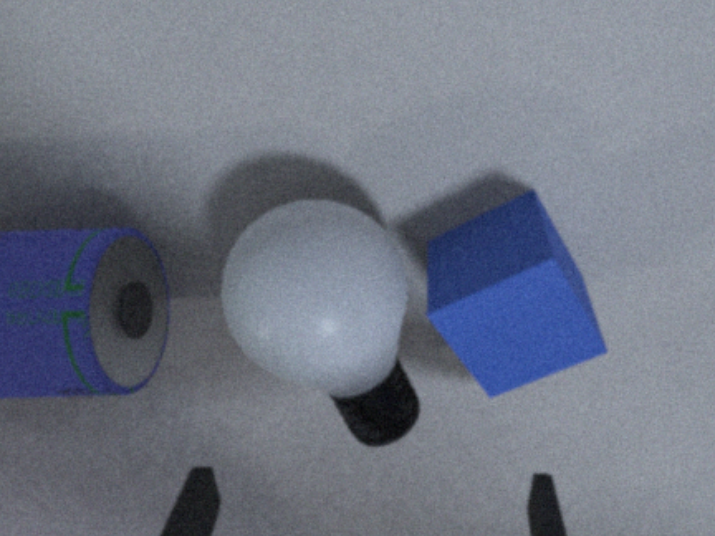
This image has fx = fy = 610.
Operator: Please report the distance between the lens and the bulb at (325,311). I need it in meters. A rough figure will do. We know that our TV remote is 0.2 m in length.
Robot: Somewhere near 0.1 m.
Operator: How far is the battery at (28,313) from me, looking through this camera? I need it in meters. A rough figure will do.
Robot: Looks like 0.11 m.
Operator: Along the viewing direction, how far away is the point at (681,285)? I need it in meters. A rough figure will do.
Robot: Approximately 0.13 m.
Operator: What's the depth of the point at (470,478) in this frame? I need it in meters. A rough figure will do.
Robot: The camera is 0.18 m from the point at (470,478).
